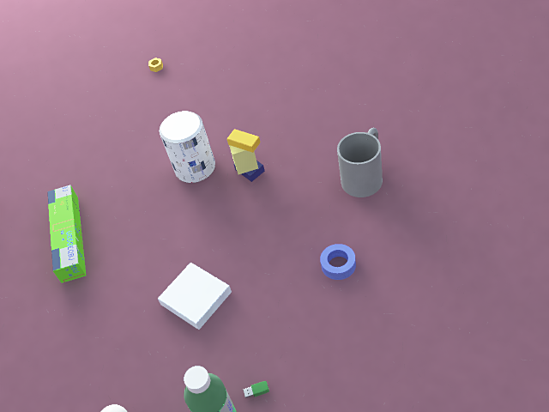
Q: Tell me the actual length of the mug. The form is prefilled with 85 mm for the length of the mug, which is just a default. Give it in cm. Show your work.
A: Depth ≈ 117.8 cm
Edge pixels: (357, 132), (364, 196)
Apparent size = √((364 - 357)² + (196 - 132)²) = 64 px
Focal length ≈ 720 px
Real size = depth × apparent size / focal length = 117.8 × 64 / 720 = 10.5 cm
